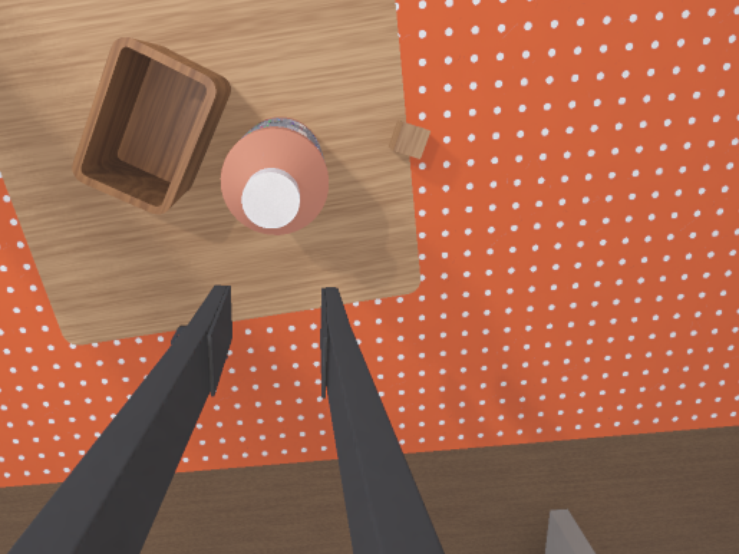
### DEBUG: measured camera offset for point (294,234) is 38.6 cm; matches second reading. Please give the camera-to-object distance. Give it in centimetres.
38.6

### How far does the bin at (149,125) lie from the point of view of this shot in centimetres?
33

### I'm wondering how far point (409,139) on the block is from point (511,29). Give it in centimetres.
11.3

